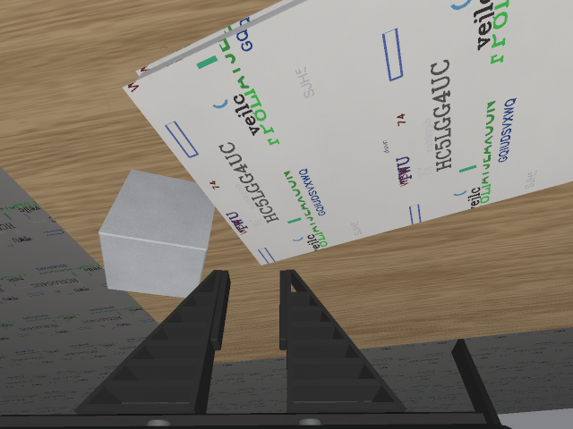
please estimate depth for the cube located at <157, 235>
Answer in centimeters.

Somewhere near 13.9 centimeters.

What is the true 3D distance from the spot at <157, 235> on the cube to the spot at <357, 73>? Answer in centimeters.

roughly 10.8 centimeters

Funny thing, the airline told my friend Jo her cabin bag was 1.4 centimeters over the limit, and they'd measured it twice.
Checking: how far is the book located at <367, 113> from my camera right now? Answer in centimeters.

I'd estimate 12.8 centimeters.

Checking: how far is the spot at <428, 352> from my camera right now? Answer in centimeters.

I'd say 219.6 centimeters.

